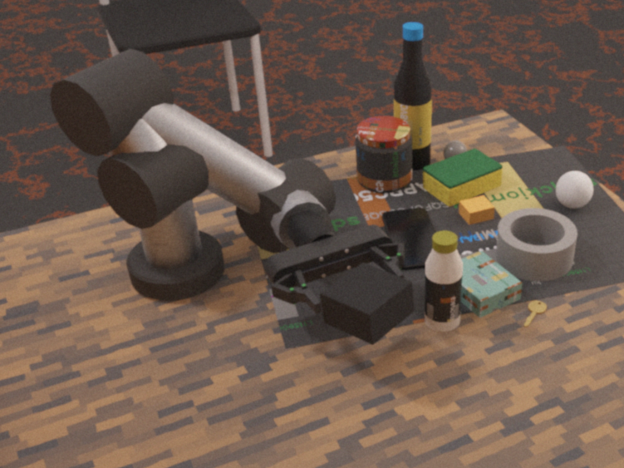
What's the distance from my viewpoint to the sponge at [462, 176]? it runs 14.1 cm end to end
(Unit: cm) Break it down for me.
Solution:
Real span ≈ 14.1 cm (from the question)
Edges: (427, 190), (498, 163)
Apparent span = sqrt((498 - 427)^2 + (190 - 163)^2) = 76 px
Focal length ≈ 840 px
Distance = focal length * real span / apparent span = 840 * 14.1 / 76 = 155.8 cm
